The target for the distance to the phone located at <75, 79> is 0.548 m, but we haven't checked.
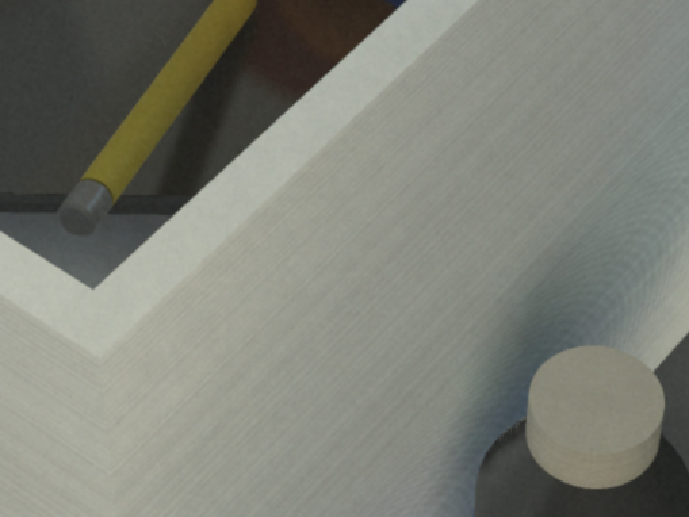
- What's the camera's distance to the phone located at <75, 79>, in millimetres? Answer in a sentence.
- The phone located at <75, 79> sits 781 mm from the camera.
